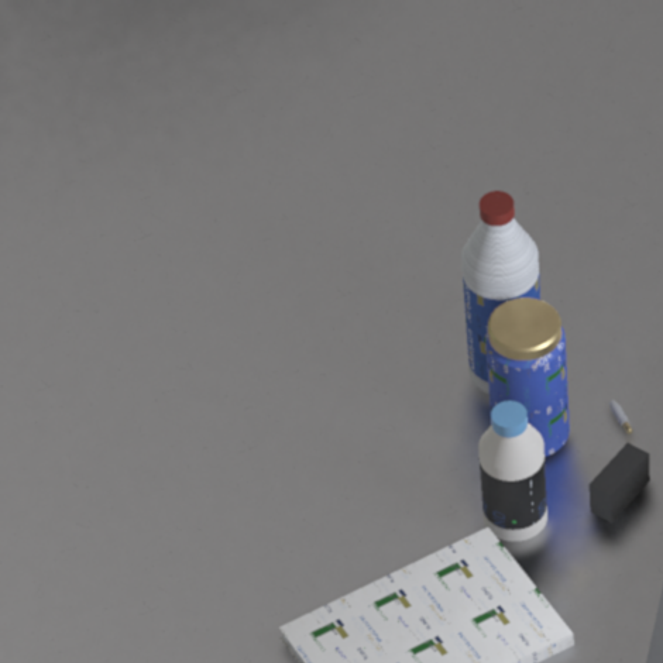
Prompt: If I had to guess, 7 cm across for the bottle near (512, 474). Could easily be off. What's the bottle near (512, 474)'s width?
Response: about 5 cm

